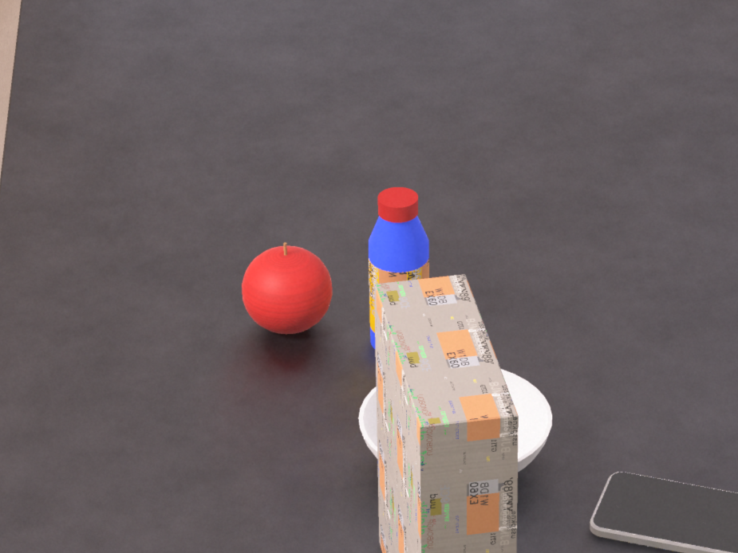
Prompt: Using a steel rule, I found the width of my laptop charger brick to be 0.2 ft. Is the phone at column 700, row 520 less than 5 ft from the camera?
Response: nope

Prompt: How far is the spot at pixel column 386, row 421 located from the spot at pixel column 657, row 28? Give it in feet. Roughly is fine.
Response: roughly 3 ft

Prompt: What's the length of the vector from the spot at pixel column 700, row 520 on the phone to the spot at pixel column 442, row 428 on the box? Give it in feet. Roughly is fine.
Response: roughly 1 ft

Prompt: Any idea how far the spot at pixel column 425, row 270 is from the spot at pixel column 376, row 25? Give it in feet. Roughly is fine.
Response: roughly 2 ft

